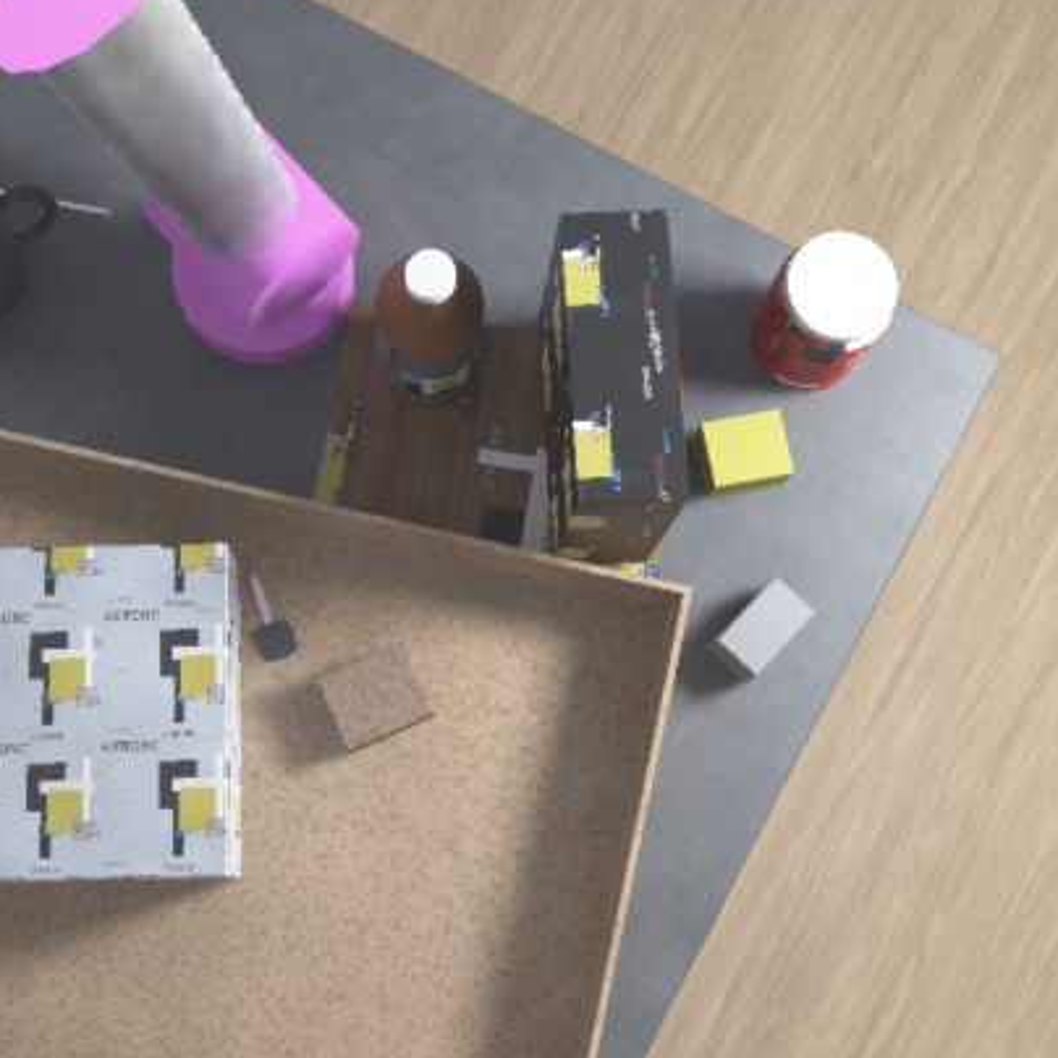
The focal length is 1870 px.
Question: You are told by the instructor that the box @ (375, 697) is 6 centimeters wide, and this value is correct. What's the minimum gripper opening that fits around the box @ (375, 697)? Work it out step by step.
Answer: Real span ≈ 6.0 cm (from the question)
There's nothing to calculate: the width is 6.0 cm.
